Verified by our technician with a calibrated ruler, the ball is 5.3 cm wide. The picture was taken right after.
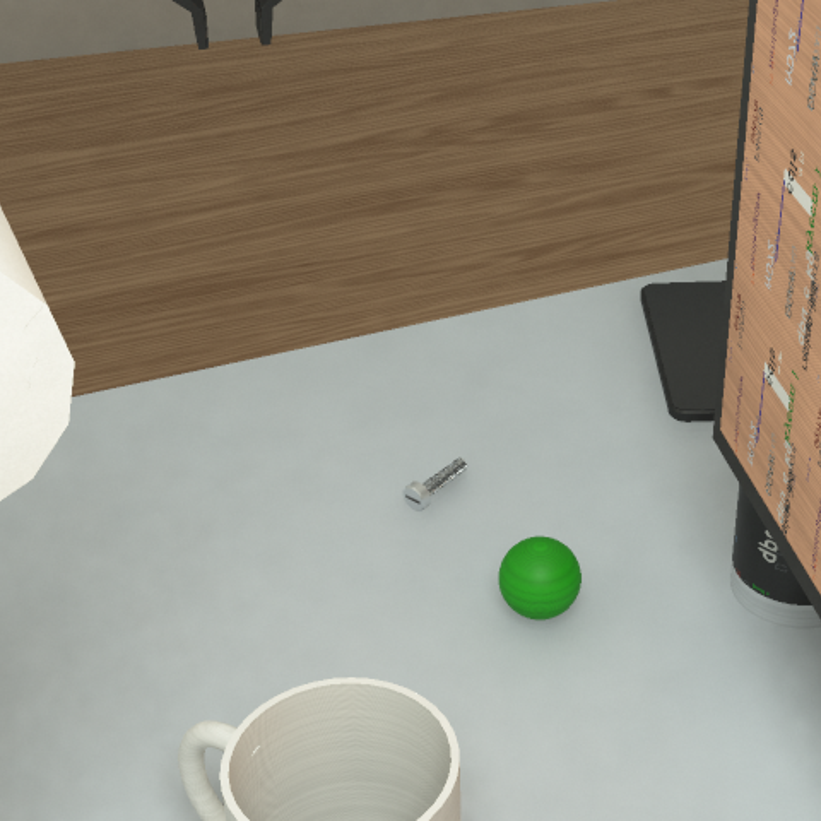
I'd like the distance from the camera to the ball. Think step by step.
Real size ≈ 5.3 cm (from the question)
Edges: (498, 578), (580, 578)
Apparent size = 580 - 498 = 82 px
Focal length ≈ 1650 px
Depth = focal length * real size / apparent size = 1650 * 5.3 / 82 = 106.6 cm
